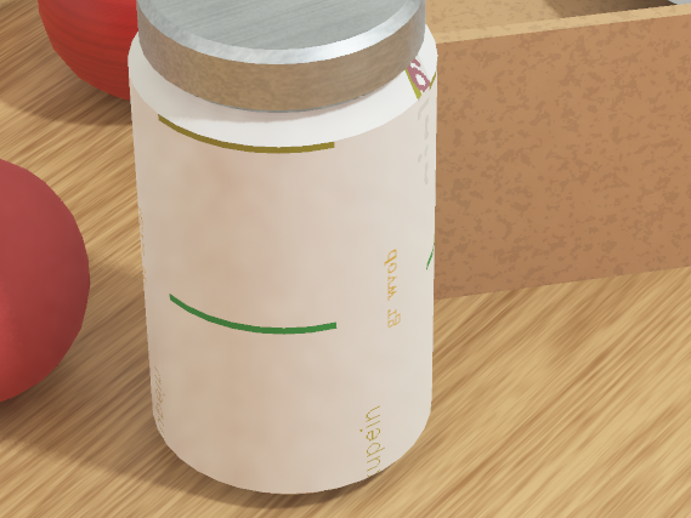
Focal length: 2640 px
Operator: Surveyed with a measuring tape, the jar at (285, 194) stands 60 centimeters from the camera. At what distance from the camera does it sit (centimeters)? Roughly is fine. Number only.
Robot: 60
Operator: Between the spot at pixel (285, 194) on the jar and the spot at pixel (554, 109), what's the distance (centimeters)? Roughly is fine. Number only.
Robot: 12
